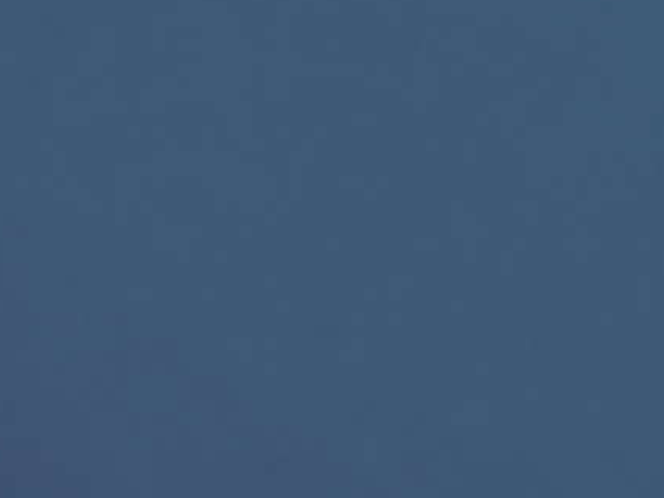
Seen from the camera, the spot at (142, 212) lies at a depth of 87 cm.
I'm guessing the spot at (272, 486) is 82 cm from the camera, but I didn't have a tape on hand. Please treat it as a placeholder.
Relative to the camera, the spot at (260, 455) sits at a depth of 90 cm.
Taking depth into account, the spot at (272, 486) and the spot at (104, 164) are 7 cm apart.
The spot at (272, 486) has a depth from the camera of 90 cm.
